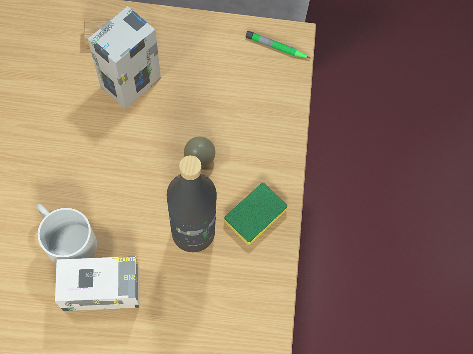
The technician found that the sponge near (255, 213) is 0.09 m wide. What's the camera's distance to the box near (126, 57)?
Roughly 1.7 m
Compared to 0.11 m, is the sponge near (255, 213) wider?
No
